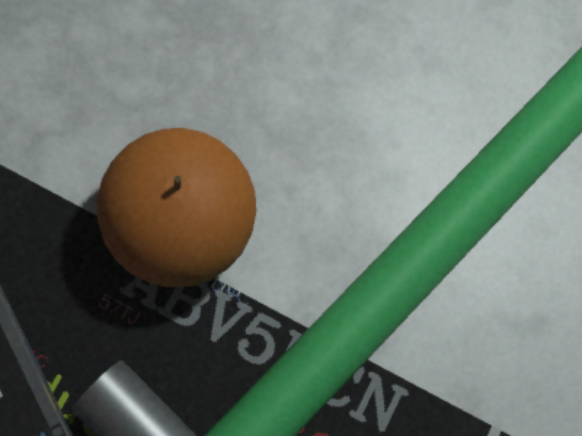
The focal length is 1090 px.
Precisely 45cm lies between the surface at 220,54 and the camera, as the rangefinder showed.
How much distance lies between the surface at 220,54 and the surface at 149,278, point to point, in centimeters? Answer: 11 centimeters
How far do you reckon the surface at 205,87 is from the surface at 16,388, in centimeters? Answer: 14.5 centimeters
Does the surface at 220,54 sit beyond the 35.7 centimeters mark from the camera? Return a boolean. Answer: true
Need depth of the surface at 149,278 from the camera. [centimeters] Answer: 39.1 centimeters
